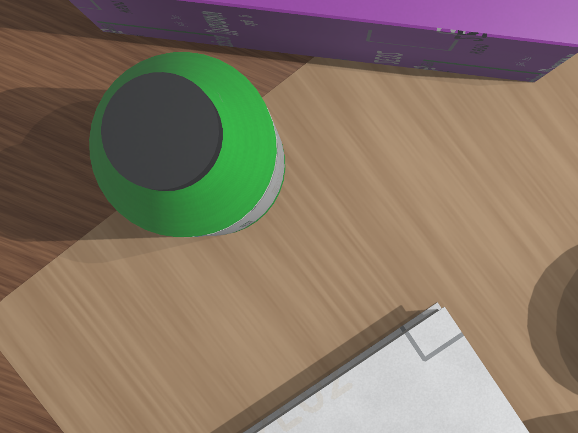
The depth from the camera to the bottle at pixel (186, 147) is 308 mm.
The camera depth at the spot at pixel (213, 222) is 352 mm.
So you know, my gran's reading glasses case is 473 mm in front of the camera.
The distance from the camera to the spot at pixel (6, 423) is 471 mm.
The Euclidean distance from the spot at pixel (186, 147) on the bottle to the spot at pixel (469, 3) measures 119 mm.
